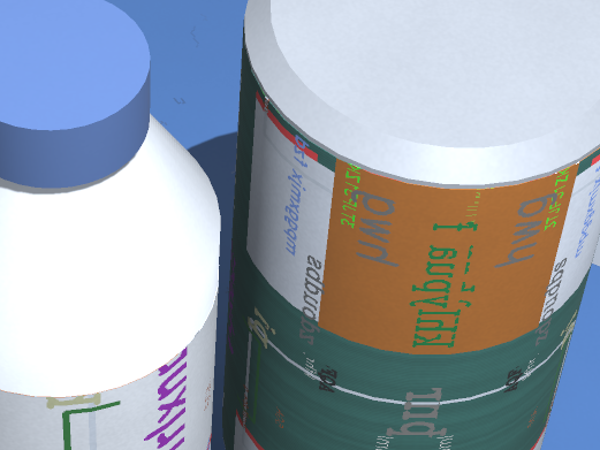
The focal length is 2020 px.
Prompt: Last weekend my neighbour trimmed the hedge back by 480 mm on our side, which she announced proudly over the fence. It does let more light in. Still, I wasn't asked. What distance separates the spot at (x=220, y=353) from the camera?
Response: It's 433 mm away.

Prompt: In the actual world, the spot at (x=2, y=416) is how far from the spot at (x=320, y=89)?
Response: Straight line: 78 mm.

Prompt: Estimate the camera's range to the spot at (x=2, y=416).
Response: About 338 mm from the camera.

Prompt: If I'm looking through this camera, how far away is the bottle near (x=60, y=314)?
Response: I'd estimate 321 mm.

